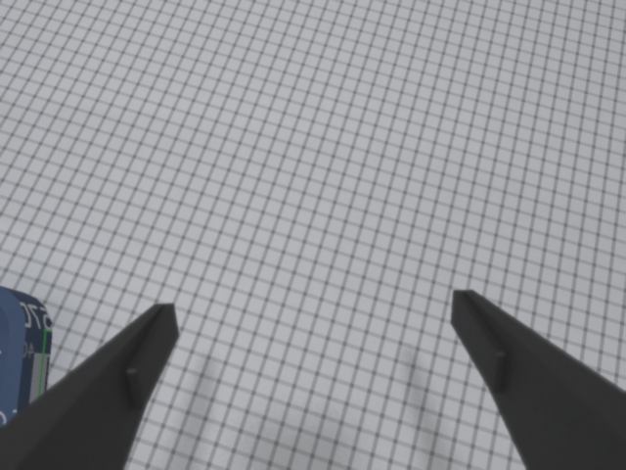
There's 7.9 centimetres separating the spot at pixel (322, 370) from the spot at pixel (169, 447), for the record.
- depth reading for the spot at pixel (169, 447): 20.6 centimetres
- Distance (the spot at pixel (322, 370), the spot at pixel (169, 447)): 7.9 centimetres
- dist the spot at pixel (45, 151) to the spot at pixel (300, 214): 14.8 centimetres
